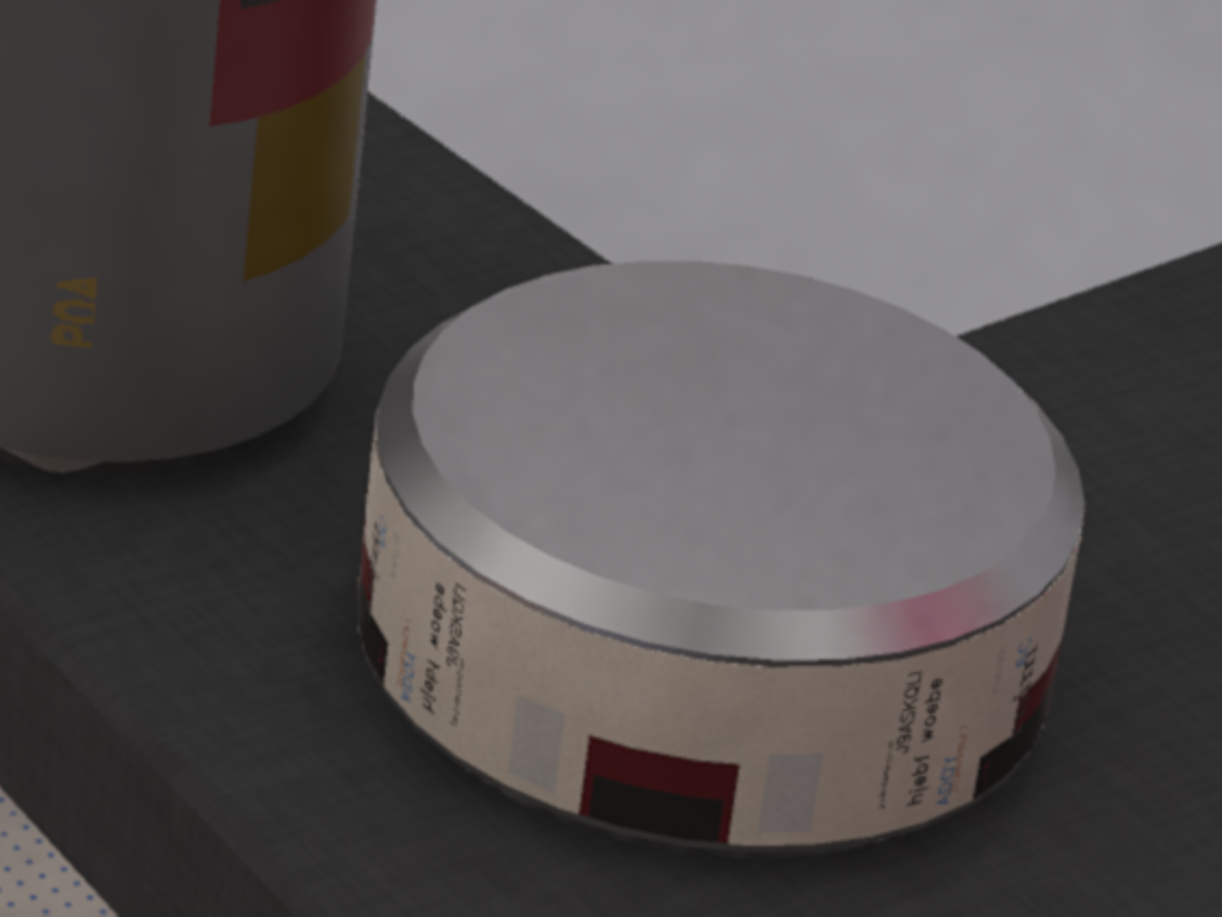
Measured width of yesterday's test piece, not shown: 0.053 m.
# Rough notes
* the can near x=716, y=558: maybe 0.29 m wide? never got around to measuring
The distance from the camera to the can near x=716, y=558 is 0.6 m.
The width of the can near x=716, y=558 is 0.082 m.
